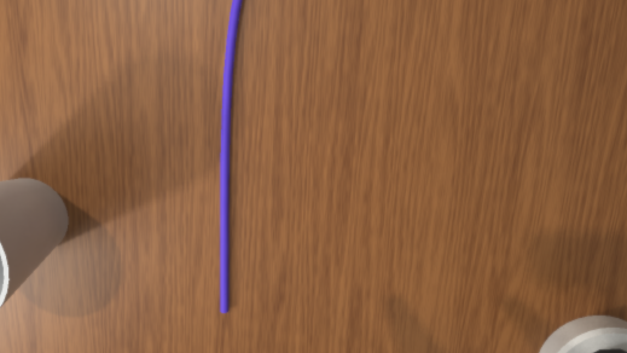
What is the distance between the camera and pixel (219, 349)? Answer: About 39 cm.
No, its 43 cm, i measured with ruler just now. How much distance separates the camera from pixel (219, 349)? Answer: 43 cm.
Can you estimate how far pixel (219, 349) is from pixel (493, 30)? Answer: About 36.6 cm.
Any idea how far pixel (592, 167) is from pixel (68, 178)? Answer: About 44.4 cm.
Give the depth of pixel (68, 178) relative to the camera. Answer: About 39.1 cm.
